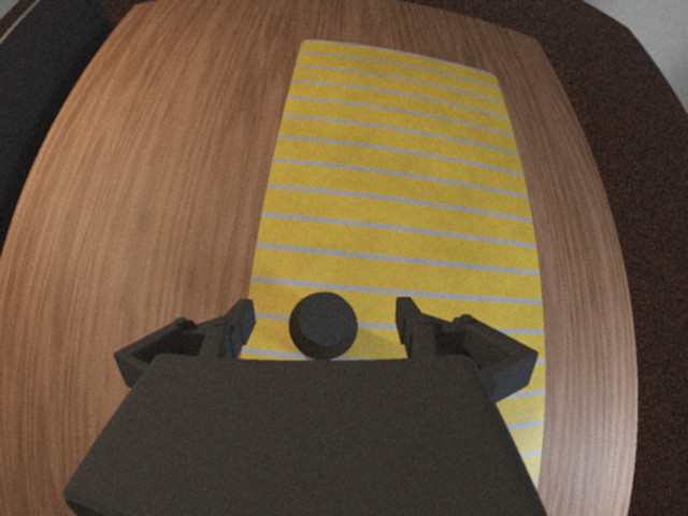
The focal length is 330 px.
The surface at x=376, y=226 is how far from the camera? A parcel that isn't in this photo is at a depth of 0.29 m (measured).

Maybe 0.327 m.

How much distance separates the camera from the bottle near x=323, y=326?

0.181 m or so.

